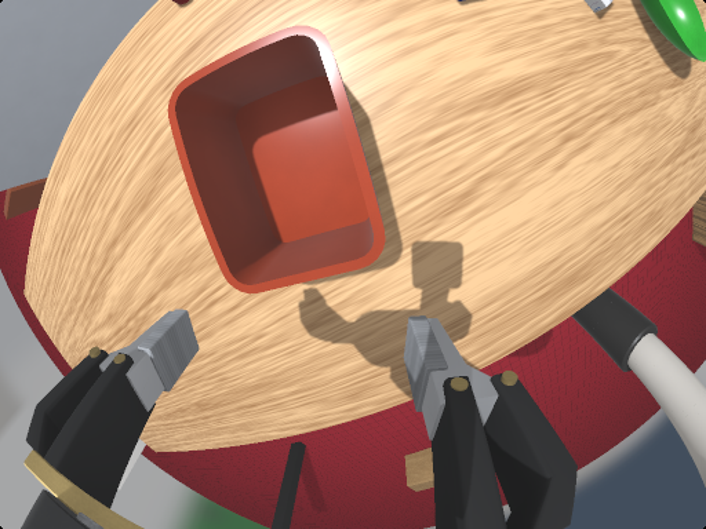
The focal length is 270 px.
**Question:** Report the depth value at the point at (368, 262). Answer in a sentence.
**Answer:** The distance between the lens and the point at (368, 262) is 5.4 inches.

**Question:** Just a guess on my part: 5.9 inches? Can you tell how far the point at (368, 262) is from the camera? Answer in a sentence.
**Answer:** The distance from the camera to the point at (368, 262) is 5.4 inches.

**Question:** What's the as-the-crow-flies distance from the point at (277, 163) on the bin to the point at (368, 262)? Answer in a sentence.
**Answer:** The point at (277, 163) on the bin and the point at (368, 262) are 4.5 inches apart.

